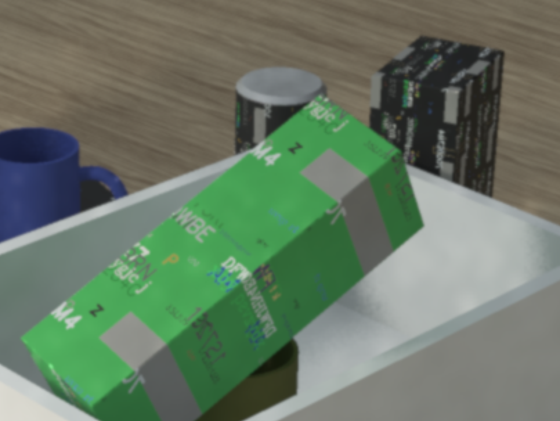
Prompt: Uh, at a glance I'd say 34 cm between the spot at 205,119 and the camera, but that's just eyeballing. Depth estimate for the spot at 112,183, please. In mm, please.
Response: Roughly 1438 millimeters from the viewpoint.

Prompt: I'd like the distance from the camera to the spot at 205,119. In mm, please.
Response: Somewhere near 1754 millimeters.

